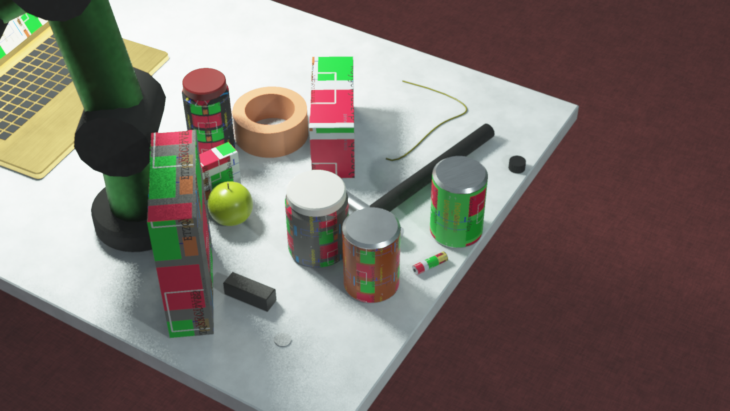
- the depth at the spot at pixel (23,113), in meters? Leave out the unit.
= 1.7
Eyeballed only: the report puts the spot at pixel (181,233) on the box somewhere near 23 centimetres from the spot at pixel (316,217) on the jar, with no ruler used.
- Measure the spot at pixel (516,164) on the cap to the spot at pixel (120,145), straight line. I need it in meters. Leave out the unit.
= 0.58
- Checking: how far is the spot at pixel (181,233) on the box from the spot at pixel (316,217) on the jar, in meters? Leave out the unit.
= 0.21
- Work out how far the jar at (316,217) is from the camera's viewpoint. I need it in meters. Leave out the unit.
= 1.42
